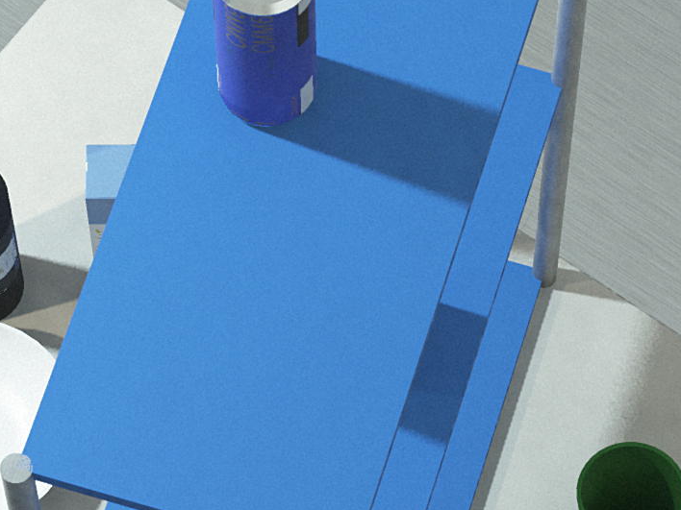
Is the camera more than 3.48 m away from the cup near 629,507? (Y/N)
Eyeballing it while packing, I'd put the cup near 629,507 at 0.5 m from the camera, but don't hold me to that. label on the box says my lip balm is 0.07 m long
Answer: N.
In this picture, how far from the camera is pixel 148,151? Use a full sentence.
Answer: Pixel 148,151 has a depth from the camera of 2.17 m.
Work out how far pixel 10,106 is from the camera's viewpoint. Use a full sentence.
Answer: The camera sees pixel 10,106 at a depth of 2.84 m.
